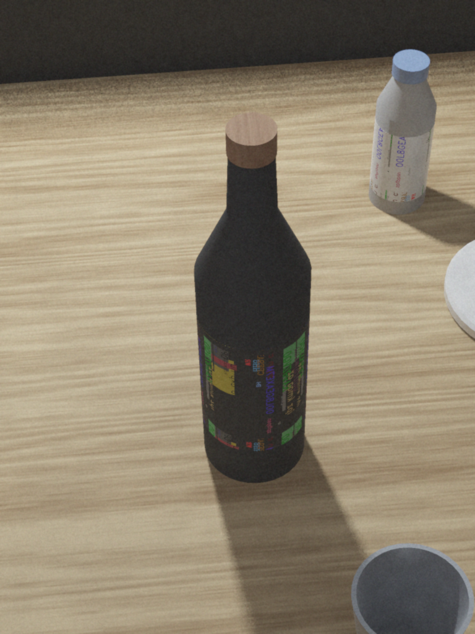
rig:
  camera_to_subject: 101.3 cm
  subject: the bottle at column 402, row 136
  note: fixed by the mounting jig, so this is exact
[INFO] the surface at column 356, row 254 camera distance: 104.6 cm
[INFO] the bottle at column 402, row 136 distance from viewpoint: 101.3 cm
